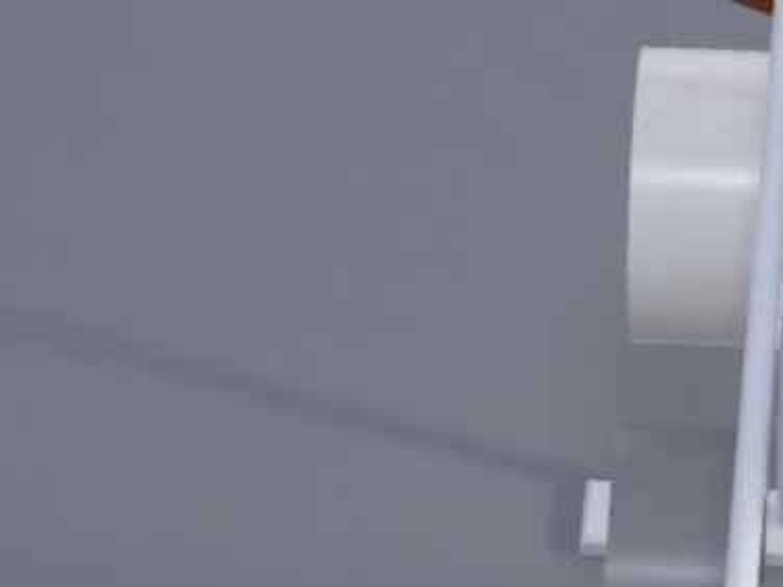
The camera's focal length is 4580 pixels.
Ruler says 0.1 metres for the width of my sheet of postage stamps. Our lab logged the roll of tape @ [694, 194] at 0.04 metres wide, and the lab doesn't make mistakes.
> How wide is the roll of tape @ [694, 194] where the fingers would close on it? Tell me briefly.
0.04 metres wide.
